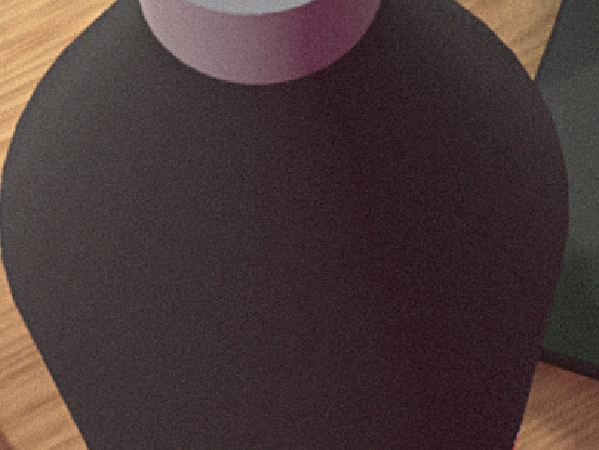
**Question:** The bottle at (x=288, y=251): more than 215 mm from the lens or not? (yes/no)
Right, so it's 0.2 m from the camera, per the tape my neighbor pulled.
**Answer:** No

